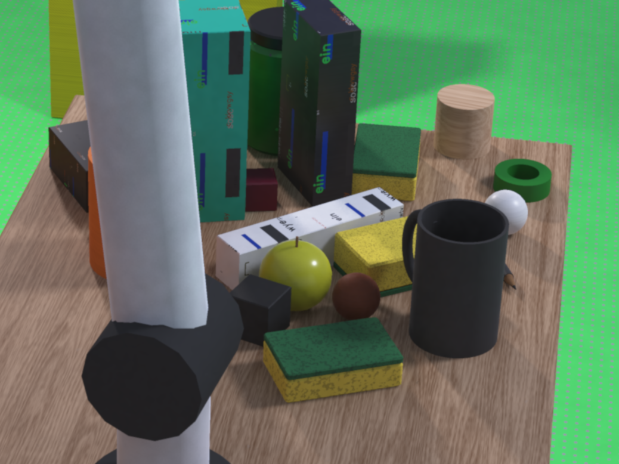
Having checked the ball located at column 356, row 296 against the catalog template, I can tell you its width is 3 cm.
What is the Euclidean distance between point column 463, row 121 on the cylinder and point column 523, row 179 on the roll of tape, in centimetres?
I get 6 cm.
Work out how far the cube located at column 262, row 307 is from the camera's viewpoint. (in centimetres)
It's 130 cm away.
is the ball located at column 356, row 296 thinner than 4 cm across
yes
